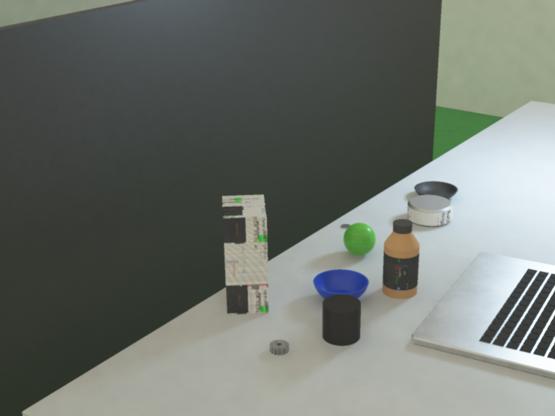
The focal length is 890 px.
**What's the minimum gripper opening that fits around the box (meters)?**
0.06 meters

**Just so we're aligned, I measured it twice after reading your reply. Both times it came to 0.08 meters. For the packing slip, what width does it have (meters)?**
0.08 meters

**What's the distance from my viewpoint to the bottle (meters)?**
1.77 meters

